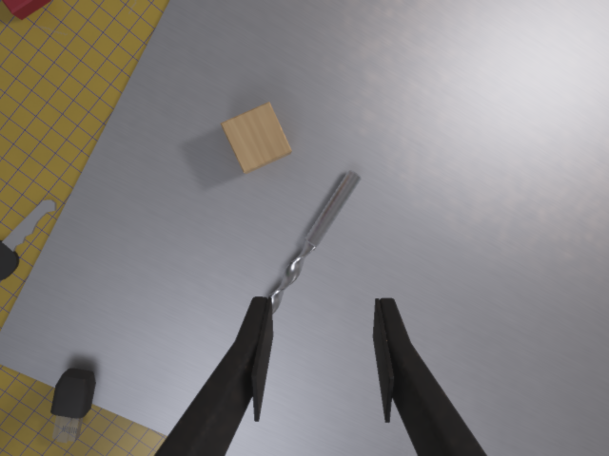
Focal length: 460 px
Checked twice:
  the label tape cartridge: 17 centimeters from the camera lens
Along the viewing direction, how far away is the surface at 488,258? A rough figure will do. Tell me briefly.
Close to 27 centimeters.
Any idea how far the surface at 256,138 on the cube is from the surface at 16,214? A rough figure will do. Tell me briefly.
Straight line: 14 centimeters.
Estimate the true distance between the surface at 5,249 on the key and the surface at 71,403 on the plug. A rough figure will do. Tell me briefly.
Just about 9 centimeters.
